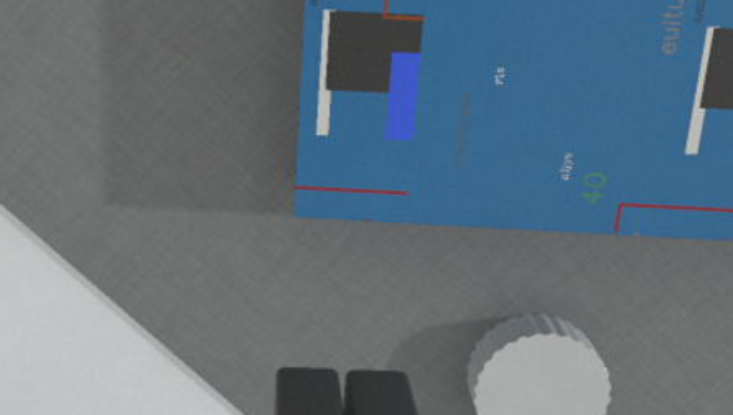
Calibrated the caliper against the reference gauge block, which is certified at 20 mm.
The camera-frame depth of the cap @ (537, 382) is 256 mm.
